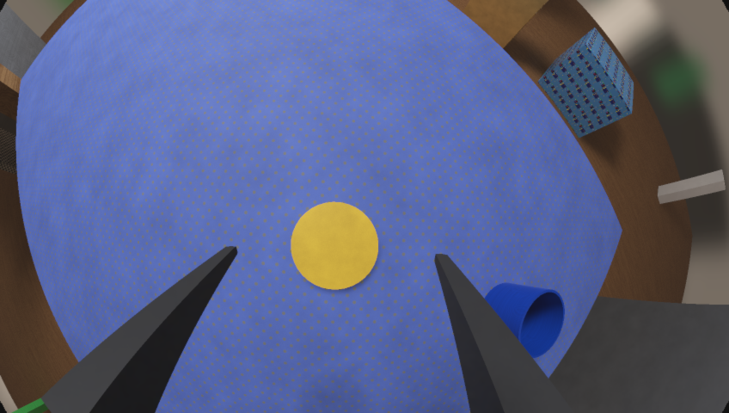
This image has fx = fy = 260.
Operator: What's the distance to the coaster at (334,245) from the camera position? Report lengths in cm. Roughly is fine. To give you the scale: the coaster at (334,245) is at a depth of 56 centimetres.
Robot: 56 centimetres
